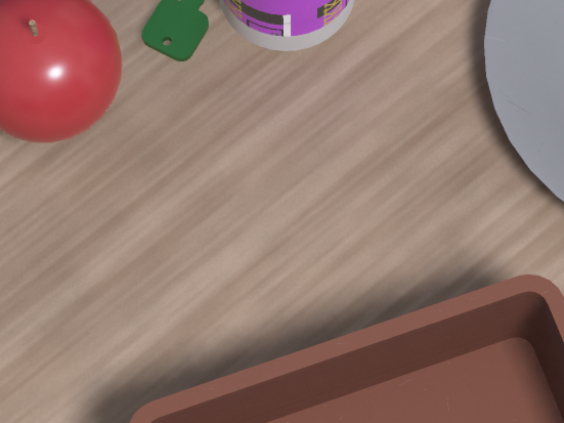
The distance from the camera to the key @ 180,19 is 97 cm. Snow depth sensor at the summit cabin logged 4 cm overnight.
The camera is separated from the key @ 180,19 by 97 cm.
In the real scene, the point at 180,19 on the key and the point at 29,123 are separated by 9 cm, point to point.
